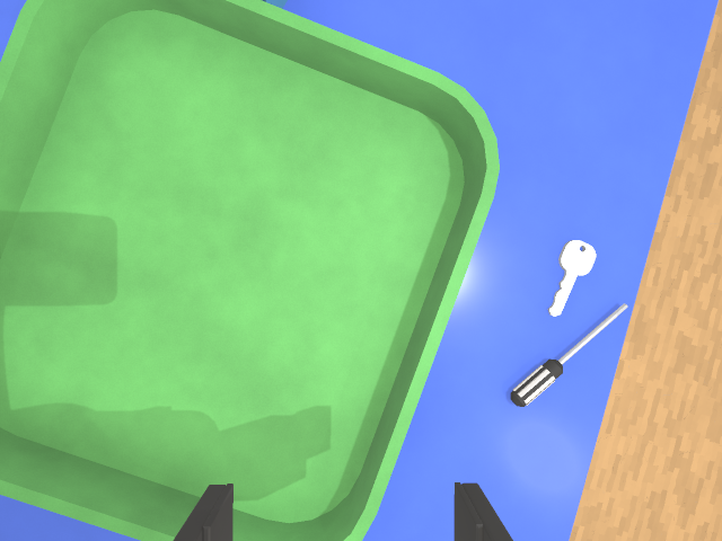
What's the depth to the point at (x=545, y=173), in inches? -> 12
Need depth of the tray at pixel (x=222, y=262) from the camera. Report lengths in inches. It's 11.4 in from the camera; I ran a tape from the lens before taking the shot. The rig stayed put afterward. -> 11.4
